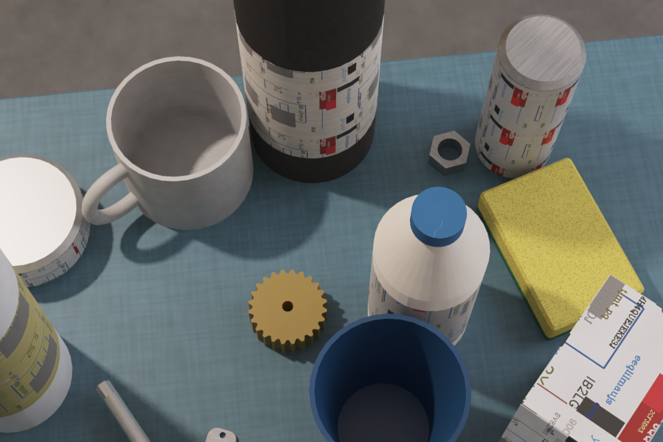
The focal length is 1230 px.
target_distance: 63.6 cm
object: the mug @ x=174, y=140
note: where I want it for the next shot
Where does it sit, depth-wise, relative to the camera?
85.6 cm
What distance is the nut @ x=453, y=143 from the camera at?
85.3 cm
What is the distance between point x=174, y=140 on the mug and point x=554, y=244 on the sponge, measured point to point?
27 cm
